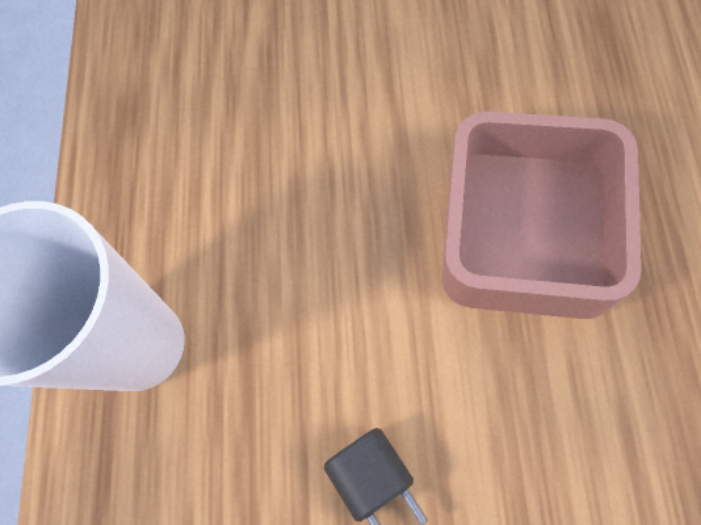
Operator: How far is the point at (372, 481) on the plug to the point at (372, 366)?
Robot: around 6 centimeters
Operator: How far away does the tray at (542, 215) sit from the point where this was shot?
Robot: around 31.3 centimeters
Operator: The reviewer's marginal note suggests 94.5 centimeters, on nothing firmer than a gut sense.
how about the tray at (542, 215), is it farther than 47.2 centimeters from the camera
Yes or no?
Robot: no
